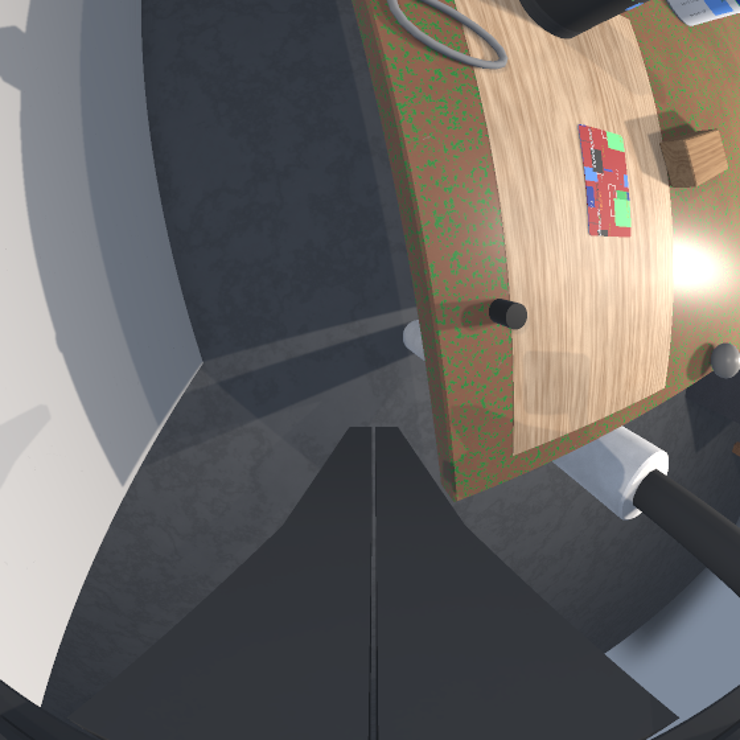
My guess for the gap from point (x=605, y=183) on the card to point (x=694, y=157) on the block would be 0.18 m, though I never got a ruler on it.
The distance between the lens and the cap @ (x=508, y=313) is 0.2 m.
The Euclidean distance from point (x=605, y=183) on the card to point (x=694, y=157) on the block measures 0.12 m.
